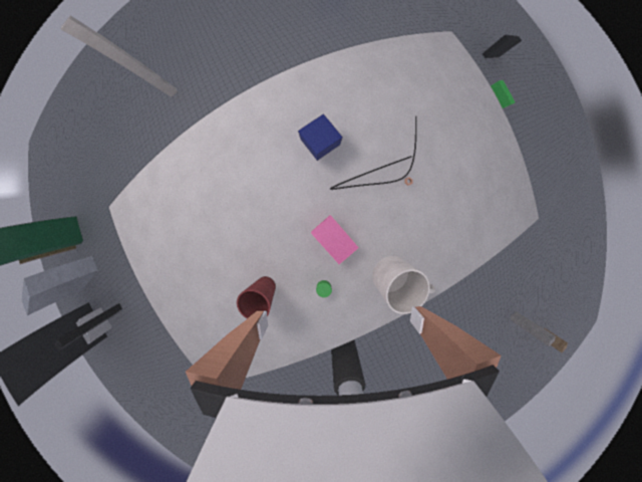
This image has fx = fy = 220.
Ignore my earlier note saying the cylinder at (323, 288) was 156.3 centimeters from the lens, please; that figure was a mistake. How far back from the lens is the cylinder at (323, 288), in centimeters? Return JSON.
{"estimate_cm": 45.6}
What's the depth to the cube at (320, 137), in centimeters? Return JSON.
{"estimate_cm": 37.1}
